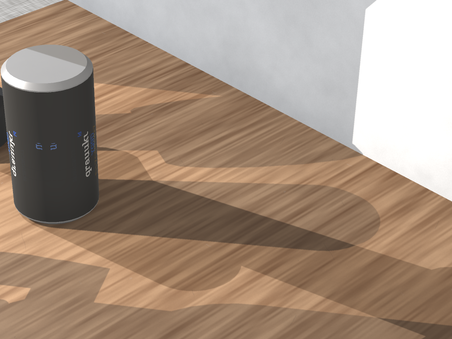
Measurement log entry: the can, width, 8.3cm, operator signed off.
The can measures 8.3cm across.
